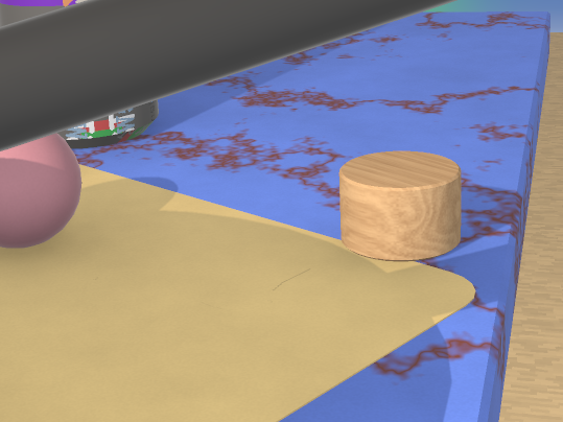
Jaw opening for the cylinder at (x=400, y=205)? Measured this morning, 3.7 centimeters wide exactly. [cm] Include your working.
True size ≈ 3.7 cm (your figure)
Answer: 3.7 cm
